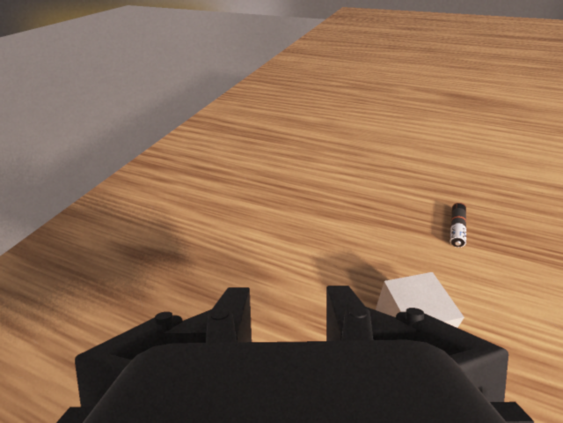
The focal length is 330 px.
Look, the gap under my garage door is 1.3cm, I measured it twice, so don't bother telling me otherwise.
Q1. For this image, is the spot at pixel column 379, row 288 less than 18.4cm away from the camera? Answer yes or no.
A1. no

